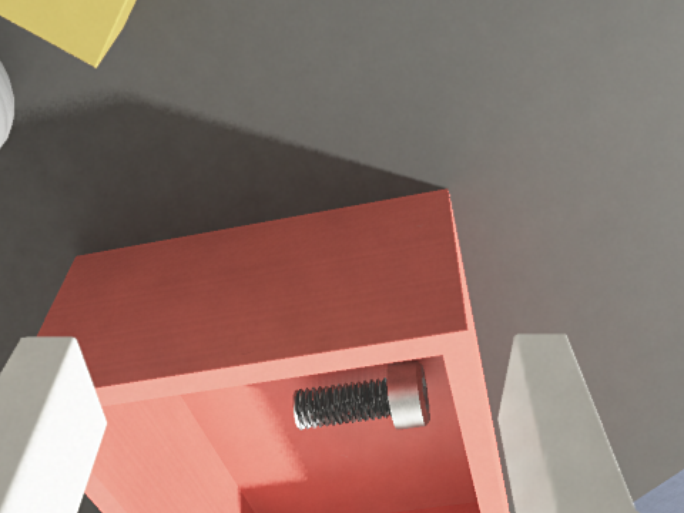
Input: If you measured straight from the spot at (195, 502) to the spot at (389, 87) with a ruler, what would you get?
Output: 18.6 cm
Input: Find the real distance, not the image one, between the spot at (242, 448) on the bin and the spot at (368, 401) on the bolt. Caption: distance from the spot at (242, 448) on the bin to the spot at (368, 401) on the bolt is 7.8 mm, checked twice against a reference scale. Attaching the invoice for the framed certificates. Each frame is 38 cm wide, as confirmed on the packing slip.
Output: That 7.8 mm doesn't fit this picture. I'd estimate 7.8 cm.
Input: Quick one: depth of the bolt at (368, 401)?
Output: 26.8 cm
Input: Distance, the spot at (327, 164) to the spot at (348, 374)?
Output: 9.6 cm
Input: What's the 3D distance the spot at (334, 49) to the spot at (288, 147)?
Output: 3.5 cm
